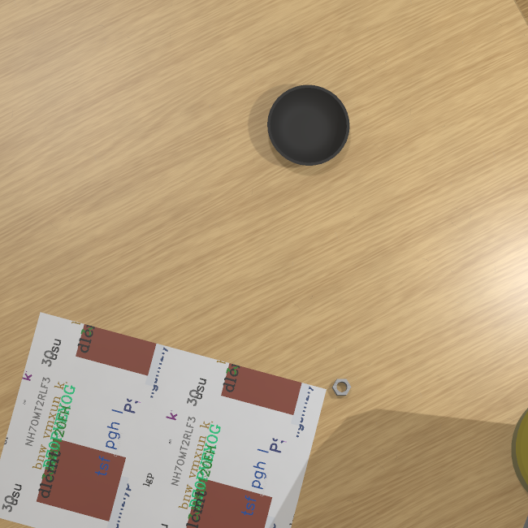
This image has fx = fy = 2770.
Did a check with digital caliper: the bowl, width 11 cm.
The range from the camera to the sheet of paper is 367 cm.
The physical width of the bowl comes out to 11 cm.
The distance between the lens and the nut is 367 cm.
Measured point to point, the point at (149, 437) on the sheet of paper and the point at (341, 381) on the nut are 26 cm apart.
